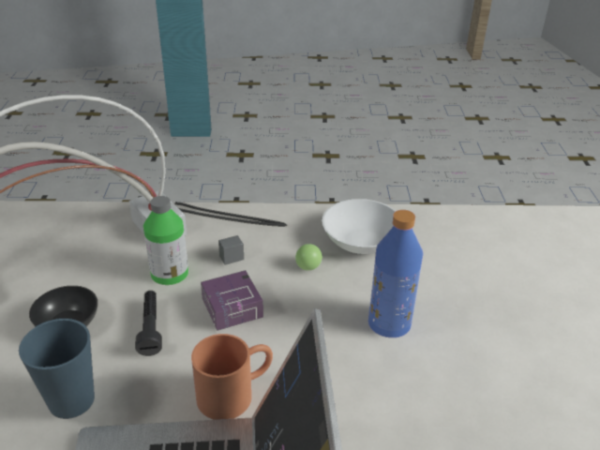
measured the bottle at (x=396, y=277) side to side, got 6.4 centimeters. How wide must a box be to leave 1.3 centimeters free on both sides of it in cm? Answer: Going by the figure you gave, it's 9 centimeters.
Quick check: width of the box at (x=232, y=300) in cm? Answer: 8 centimeters wide.
